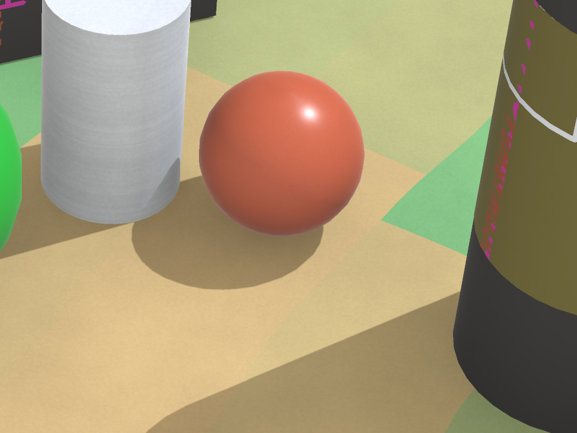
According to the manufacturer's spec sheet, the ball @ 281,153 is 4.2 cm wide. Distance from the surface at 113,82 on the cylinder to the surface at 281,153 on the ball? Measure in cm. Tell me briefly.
4.5 cm
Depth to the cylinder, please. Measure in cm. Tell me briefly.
Depth: 54.1 cm.
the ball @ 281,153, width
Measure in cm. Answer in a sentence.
You said it's 4.2 cm.
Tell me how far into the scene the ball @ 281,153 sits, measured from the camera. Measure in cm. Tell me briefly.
54.3 cm.
